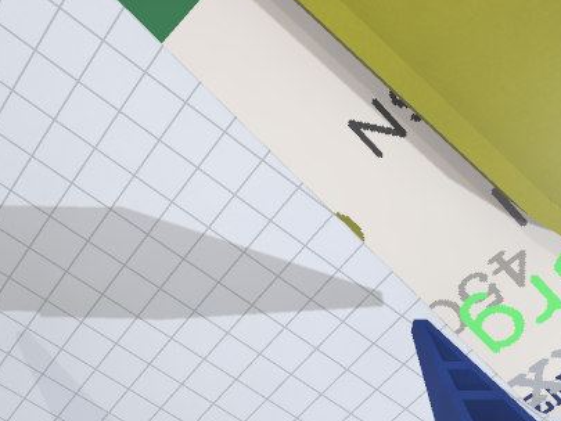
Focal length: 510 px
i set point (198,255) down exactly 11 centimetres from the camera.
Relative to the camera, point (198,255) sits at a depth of 11 centimetres.
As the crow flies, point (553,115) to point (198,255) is 7.5 centimetres.
